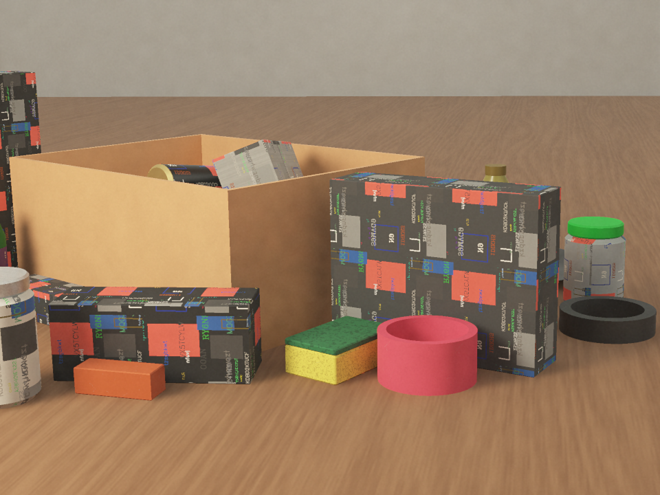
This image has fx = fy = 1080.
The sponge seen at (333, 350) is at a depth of 97.8 cm.
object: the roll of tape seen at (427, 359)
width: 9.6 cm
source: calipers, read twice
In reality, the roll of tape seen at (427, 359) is 9.6 cm wide.
